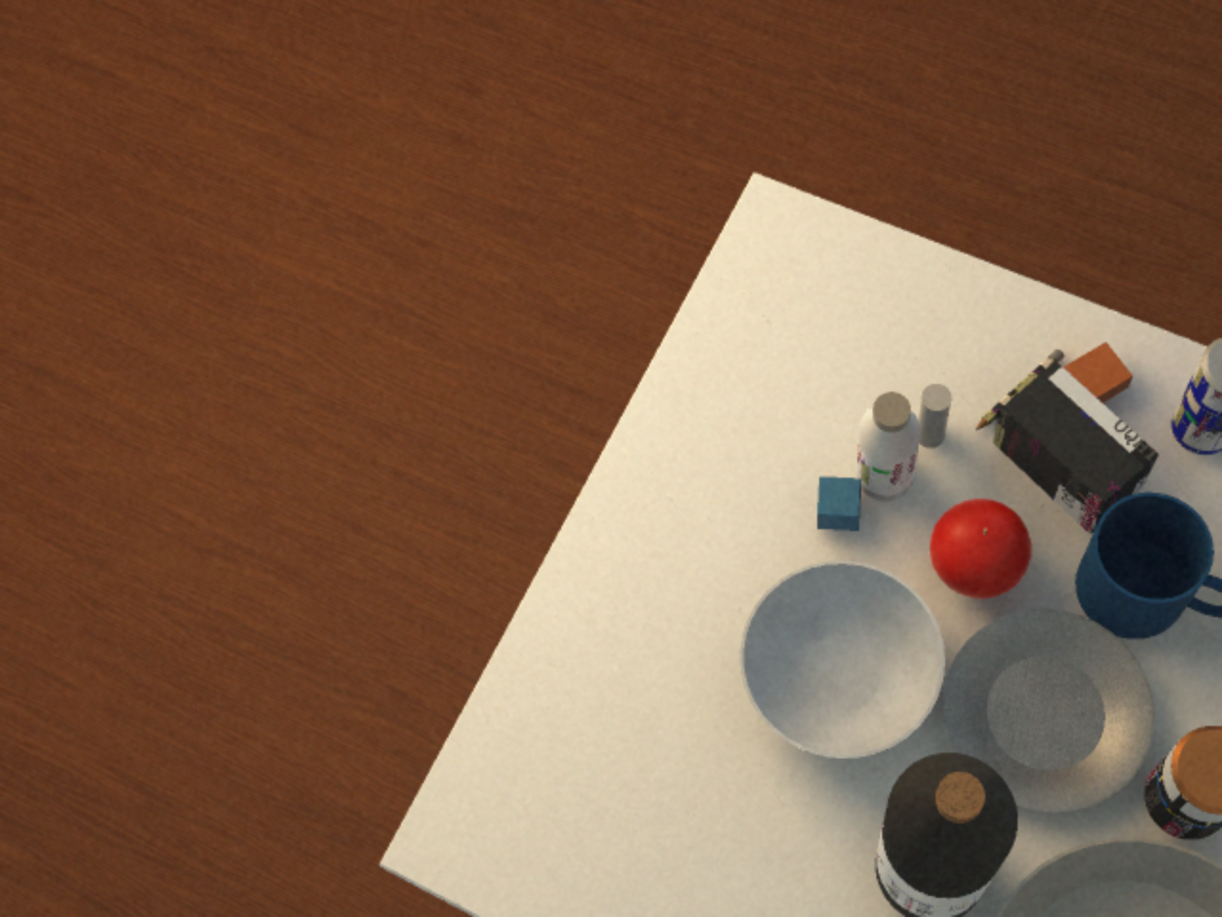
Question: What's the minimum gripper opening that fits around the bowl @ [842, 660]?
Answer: 16.2 cm

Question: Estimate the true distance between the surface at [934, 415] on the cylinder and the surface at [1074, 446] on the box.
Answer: 11.6 cm

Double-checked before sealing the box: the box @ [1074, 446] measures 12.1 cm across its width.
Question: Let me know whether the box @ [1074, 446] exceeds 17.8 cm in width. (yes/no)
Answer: no

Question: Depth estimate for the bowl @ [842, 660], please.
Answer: 145.1 cm

